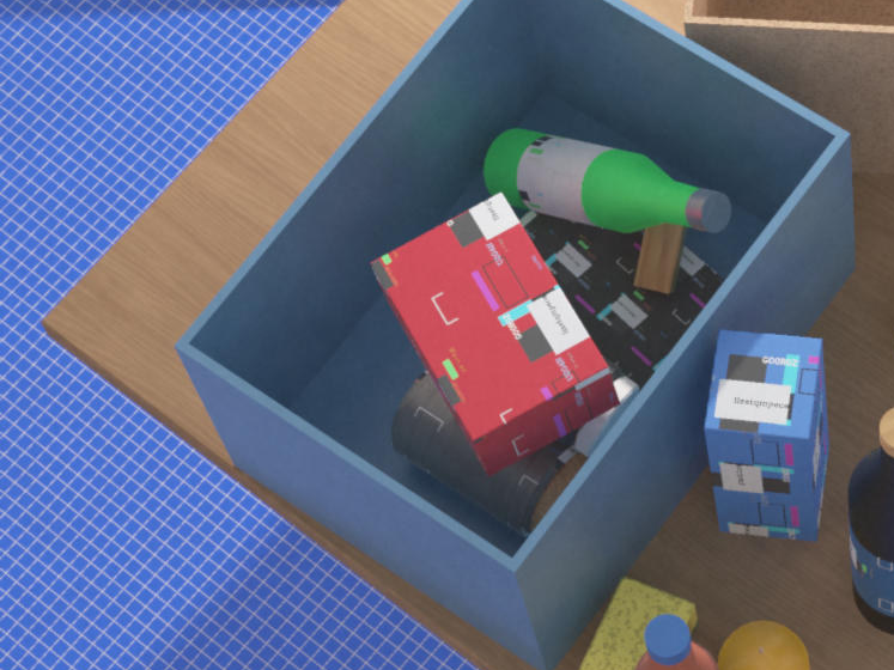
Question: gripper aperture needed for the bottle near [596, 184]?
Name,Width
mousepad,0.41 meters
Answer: Around 0.06 meters.

